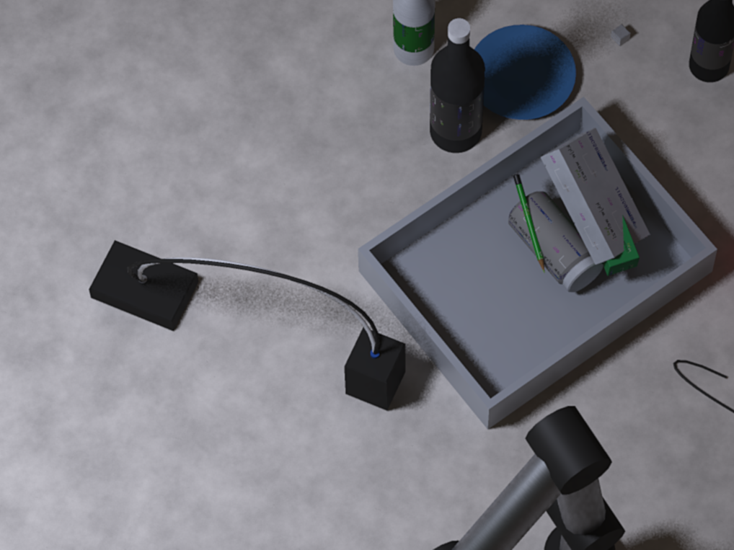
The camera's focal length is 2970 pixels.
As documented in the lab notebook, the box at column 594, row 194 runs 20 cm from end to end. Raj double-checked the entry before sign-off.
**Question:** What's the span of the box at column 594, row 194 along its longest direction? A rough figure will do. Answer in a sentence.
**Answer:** The span of the box at column 594, row 194 along its longest direction is 20 cm.

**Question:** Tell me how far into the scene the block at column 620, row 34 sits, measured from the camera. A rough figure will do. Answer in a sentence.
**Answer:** The distance between the lens and the block at column 620, row 34 is 510 cm.

